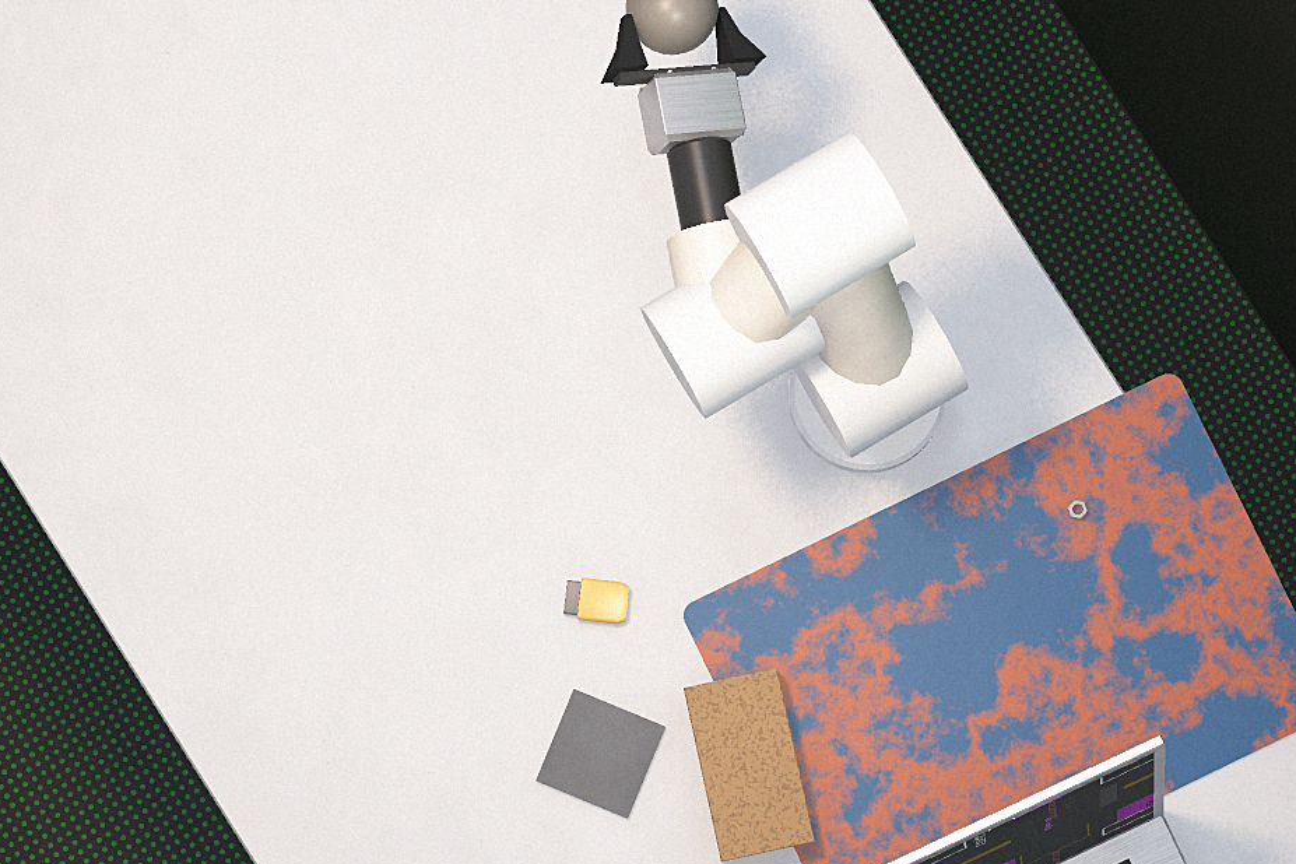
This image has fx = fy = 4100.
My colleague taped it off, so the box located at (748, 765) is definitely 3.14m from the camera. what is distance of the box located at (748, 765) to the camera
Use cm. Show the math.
Distance ≈ 314.0 cm (as stated)
There's nothing to calculate: the depth is 314.0 cm.
